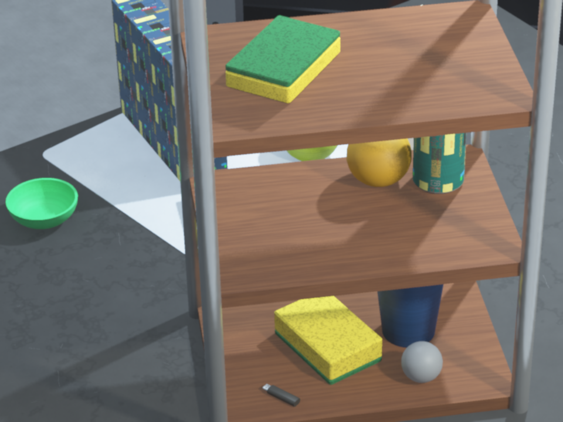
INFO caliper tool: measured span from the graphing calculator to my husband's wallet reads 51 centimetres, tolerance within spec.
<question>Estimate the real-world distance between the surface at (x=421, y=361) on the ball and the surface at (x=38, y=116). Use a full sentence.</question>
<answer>The vector from the surface at (x=421, y=361) on the ball to the surface at (x=38, y=116) has a length of 199 centimetres.</answer>
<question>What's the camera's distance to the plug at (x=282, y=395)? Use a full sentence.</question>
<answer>The camera sees the plug at (x=282, y=395) at a depth of 181 centimetres.</answer>
